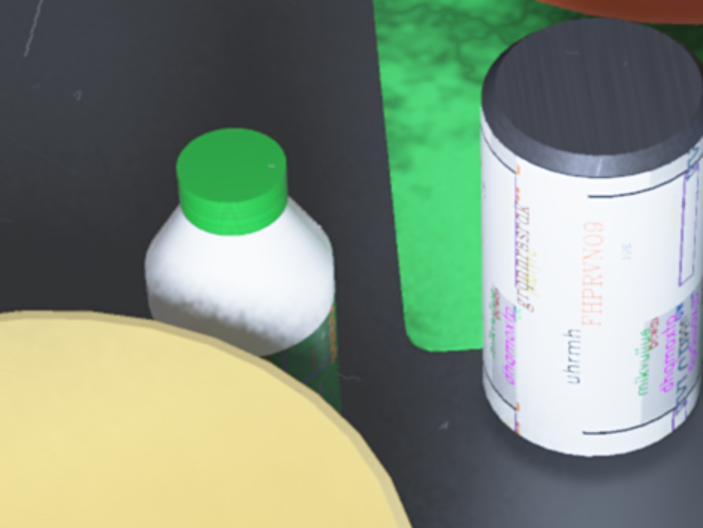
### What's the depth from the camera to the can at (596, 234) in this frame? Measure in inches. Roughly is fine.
about 37 inches

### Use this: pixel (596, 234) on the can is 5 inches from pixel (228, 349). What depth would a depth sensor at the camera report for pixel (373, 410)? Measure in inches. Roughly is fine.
about 44 inches

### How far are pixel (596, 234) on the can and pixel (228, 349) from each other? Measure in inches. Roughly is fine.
5 inches

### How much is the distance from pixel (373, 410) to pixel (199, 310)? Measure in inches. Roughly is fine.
about 5 inches

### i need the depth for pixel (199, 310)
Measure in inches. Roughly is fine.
about 41 inches

